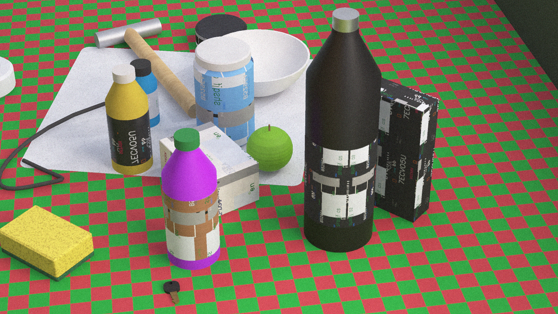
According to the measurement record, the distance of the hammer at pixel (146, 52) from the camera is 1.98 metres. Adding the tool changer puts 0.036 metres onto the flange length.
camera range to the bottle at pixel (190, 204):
1.46 metres
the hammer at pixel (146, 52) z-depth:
1.98 metres
